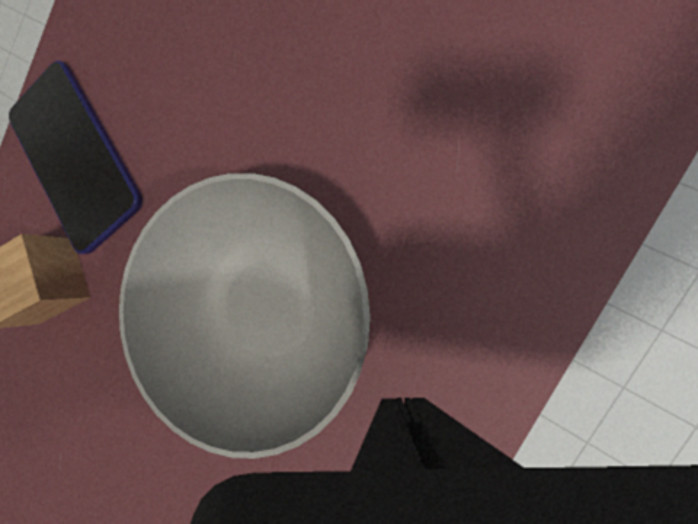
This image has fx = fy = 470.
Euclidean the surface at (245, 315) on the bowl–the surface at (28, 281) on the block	14.7cm.
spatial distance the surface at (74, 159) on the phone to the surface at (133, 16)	11.2cm.
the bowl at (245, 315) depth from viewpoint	29.3cm.
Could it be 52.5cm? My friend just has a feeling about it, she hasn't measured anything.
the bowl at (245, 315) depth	29.3cm.
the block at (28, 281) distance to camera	29.4cm.
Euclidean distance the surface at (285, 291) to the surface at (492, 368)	12.4cm.
